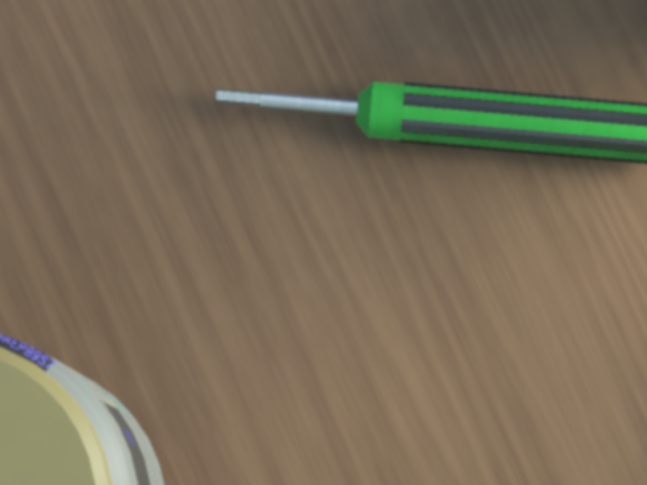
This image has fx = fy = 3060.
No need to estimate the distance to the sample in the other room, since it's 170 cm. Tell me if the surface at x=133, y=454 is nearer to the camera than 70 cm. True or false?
true
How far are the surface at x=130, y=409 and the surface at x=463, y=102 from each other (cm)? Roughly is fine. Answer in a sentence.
They're about 10 cm apart.
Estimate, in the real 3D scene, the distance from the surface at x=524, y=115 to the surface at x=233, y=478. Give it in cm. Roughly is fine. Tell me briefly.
Straight line: 10 cm.
